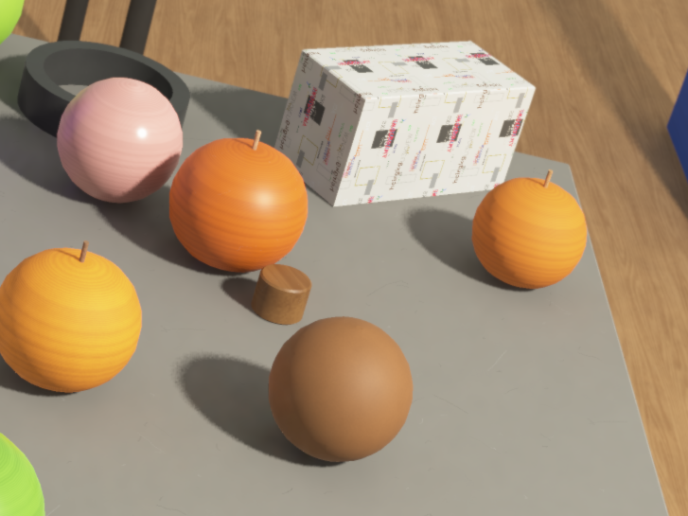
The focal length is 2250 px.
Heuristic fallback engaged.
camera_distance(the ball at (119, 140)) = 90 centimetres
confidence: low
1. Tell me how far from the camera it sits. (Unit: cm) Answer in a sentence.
It's 116.7 centimetres away.
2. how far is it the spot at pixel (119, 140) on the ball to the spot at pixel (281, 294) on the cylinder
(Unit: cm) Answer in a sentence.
It's about 12.2 centimetres.
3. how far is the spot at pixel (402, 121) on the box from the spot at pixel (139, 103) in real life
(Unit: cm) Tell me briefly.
approx 17.1 centimetres
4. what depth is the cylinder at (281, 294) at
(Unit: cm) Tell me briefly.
Depth: 113.2 centimetres.
